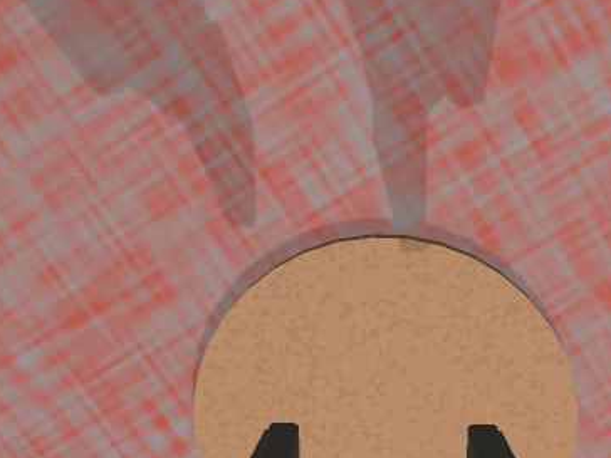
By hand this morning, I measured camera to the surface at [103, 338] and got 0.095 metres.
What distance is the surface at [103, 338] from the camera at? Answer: 0.095 metres
